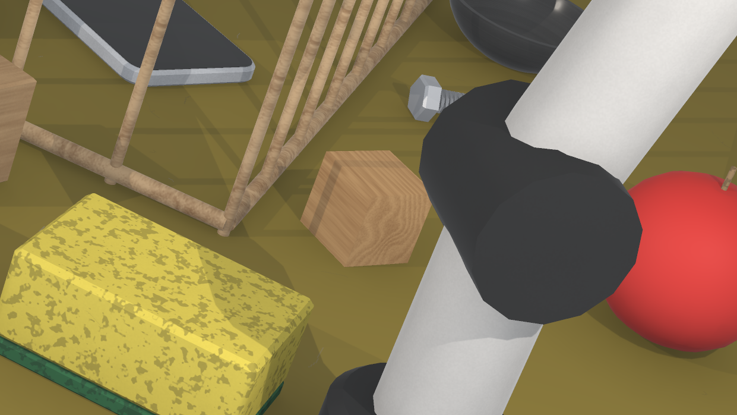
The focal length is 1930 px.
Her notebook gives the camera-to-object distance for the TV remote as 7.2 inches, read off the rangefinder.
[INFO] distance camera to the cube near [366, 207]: 29 inches.
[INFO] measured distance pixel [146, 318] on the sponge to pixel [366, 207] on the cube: 6 inches.
